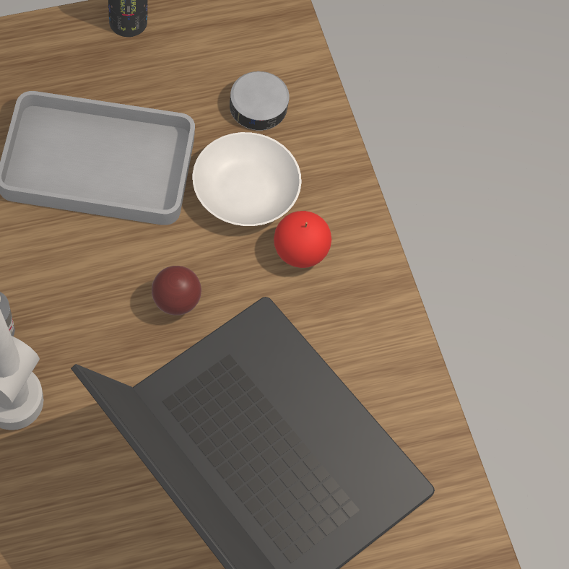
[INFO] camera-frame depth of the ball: 5.4 feet.
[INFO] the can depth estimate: 5.9 feet.
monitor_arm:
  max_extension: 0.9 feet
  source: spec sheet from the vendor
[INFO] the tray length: 0.9 feet.
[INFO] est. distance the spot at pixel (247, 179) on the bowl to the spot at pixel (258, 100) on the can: 0.4 feet.
